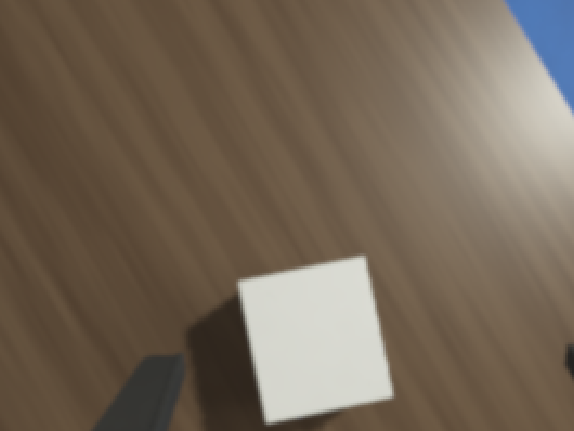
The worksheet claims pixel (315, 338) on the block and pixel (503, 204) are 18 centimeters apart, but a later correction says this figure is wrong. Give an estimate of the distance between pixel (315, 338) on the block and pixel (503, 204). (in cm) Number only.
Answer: 10.7
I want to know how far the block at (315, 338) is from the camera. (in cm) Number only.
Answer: 24
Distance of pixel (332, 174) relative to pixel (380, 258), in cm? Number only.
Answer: 4
